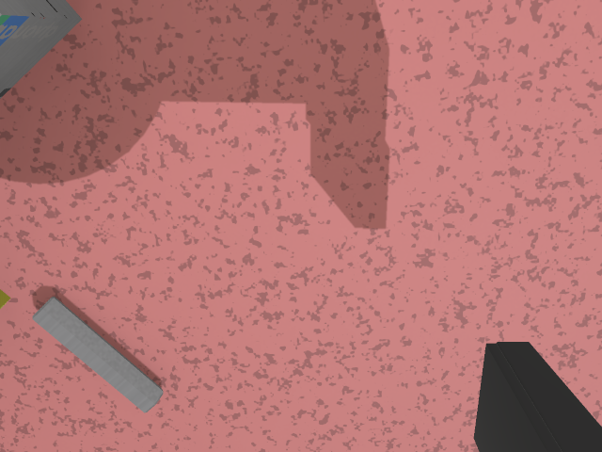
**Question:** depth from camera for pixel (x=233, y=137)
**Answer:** ~13.3 cm

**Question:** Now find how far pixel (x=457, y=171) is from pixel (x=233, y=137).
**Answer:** ~5.3 cm

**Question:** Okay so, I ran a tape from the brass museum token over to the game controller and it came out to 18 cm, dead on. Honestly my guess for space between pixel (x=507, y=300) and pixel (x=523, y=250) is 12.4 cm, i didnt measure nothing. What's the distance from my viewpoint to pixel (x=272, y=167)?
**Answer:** ~13.5 cm

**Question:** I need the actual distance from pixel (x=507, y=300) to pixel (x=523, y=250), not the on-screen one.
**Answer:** ~1.4 cm

